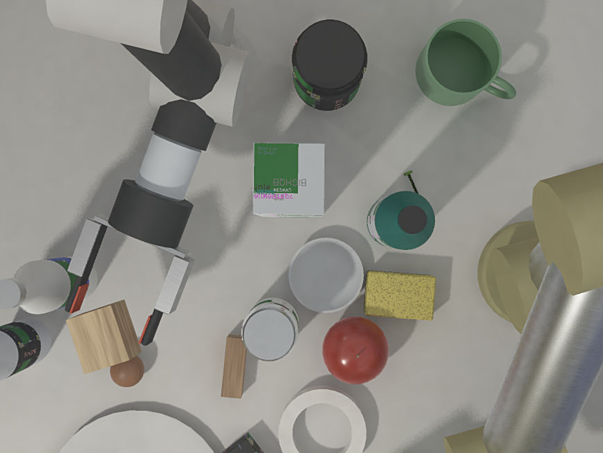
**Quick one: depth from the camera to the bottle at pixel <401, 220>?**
roughly 80.9cm

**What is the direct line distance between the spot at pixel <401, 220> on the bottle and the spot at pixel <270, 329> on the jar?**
roughly 20.2cm

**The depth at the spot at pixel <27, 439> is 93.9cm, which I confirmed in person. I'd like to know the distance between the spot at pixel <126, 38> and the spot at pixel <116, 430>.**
roughly 53.6cm

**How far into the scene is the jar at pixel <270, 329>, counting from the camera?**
roughly 82.9cm

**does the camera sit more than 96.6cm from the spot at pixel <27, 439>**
no

